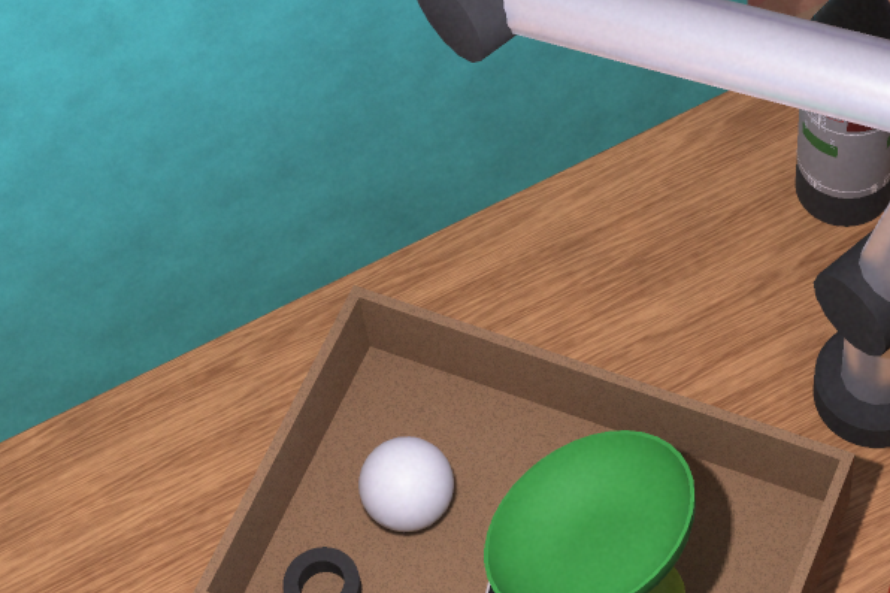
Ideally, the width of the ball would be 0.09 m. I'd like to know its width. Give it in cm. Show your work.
Depth ≈ 179.1 cm
Edges: (359, 483), (453, 483)
Span in the image = 453 - 359 = 94 px
Focal length ≈ 2580 px
Real span = depth * span in the image / focal length = 179.1 * 94 / 2580 = 6.5 cm
